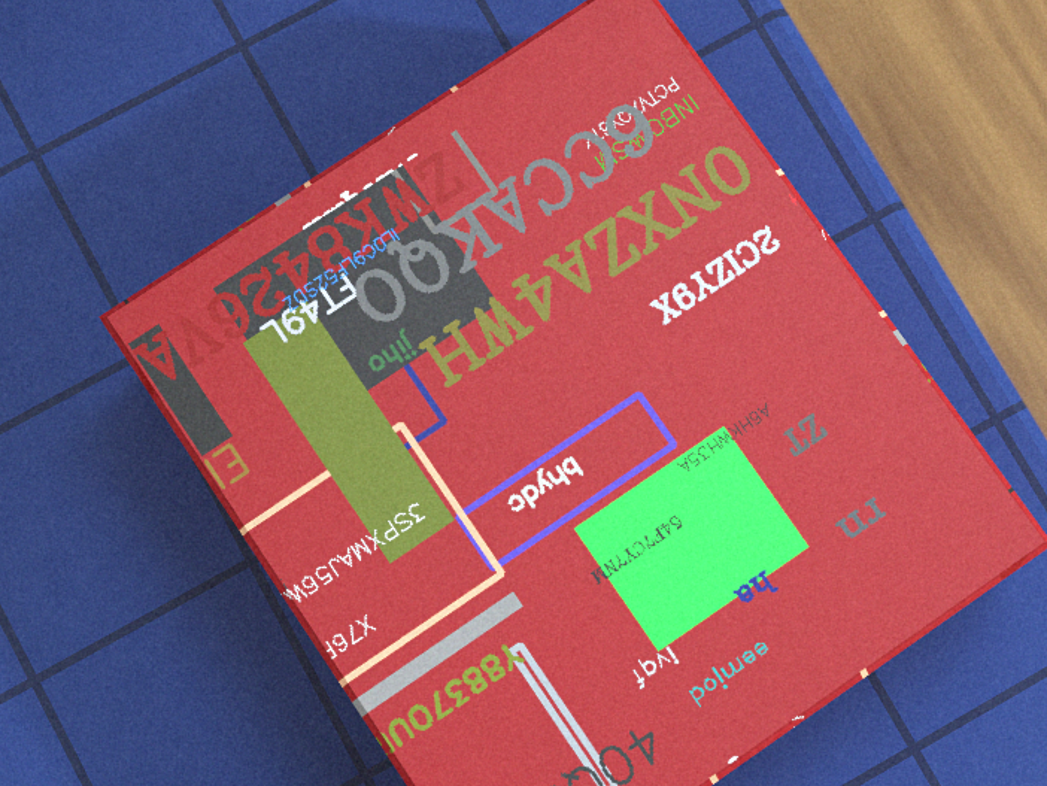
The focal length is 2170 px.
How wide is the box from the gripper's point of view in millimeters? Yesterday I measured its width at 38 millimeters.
38 millimeters.

